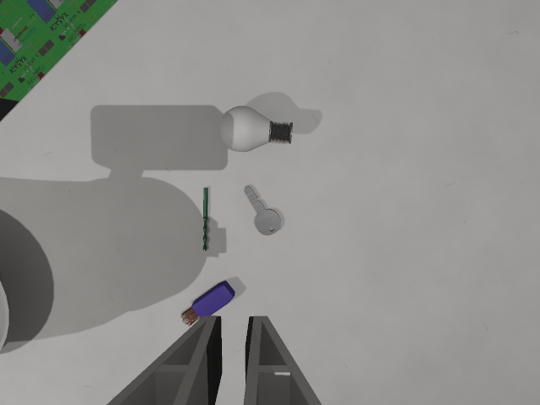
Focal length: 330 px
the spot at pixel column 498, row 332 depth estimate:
293 mm
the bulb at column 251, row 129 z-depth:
236 mm
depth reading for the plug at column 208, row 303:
281 mm
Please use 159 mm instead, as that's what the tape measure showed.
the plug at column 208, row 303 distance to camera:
159 mm
